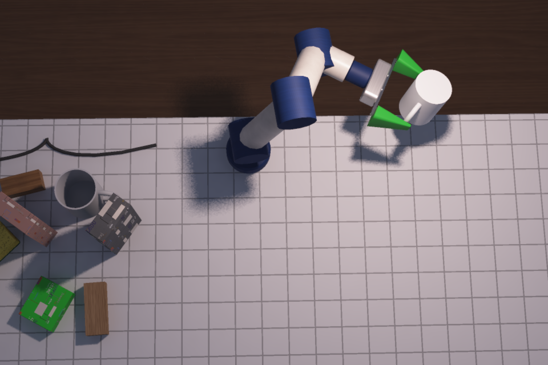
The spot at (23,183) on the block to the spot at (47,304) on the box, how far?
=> 0.25 meters
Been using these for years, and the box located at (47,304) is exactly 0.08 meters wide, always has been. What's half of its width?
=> 0.04 meters
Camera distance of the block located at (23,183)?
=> 1.83 meters
